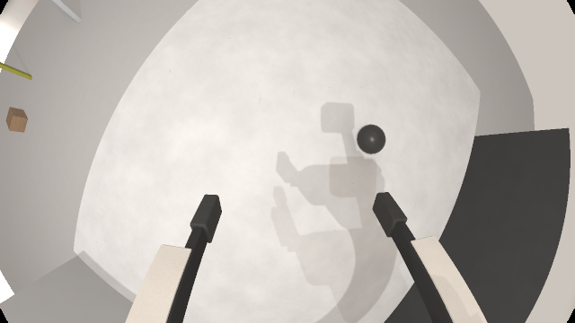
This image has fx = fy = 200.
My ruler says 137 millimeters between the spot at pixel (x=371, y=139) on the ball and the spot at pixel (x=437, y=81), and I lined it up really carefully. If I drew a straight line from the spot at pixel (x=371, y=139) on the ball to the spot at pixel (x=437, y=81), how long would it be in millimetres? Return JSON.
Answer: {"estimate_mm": 137}
